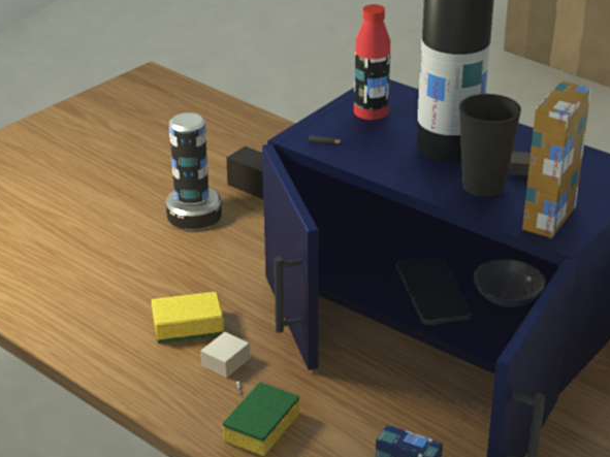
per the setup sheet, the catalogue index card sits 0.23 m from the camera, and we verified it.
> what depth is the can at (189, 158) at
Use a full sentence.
Along the camera's viewing axis, the can at (189, 158) is 1.94 m out.
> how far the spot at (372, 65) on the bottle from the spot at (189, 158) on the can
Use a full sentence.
The direct distance between the spot at (372, 65) on the bottle and the spot at (189, 158) on the can works out to 0.33 m.
